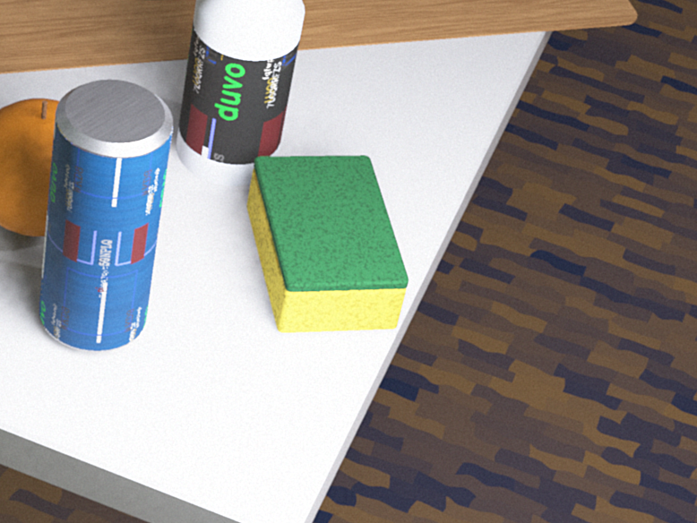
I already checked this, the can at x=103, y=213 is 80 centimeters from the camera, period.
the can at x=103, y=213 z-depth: 80 centimeters
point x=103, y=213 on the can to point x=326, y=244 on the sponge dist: 12 centimeters
